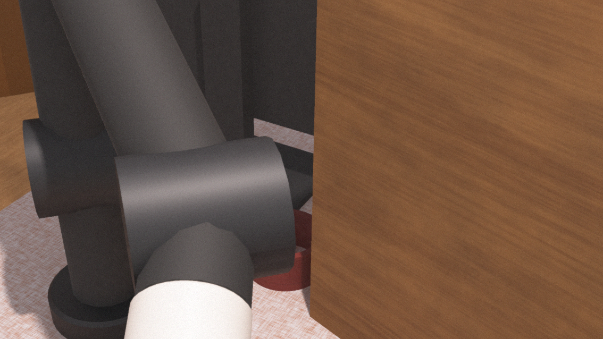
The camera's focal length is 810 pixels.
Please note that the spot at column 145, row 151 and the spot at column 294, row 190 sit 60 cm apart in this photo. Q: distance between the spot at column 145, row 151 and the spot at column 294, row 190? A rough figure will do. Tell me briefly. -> 60 cm
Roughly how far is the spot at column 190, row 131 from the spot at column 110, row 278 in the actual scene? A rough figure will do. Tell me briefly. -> 38 cm
